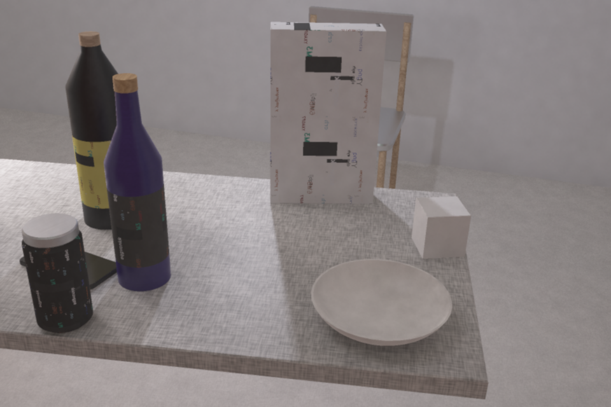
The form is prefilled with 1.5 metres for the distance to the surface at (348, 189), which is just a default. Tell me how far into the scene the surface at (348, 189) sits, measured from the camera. About 1.2 metres from the camera.
